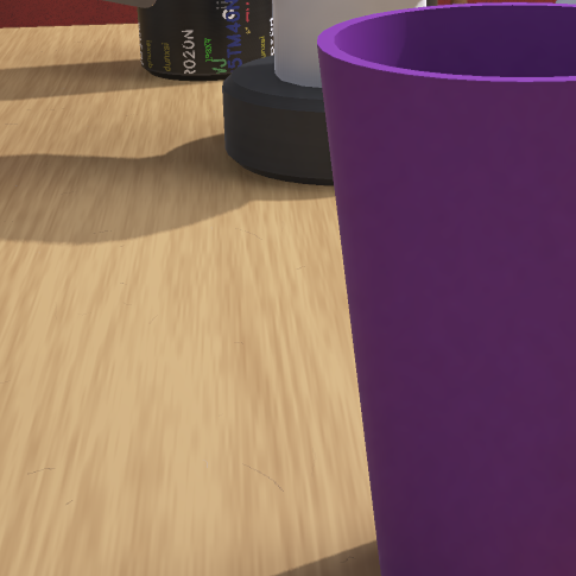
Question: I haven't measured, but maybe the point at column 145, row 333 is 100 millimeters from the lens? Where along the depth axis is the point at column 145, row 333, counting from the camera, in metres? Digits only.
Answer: 0.393

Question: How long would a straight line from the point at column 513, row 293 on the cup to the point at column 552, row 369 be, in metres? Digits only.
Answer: 0.016

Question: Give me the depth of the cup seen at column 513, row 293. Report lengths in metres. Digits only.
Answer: 0.214

